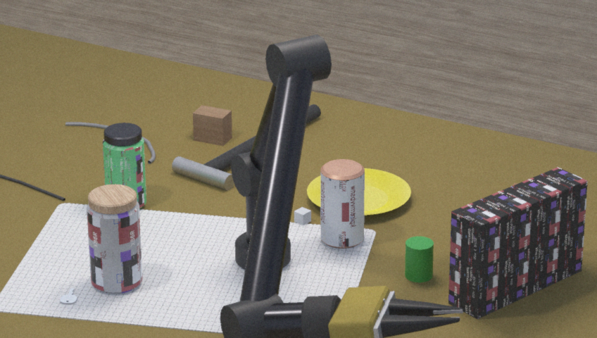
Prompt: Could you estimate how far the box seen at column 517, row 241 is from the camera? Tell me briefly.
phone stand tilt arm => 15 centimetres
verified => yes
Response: Around 280 centimetres.

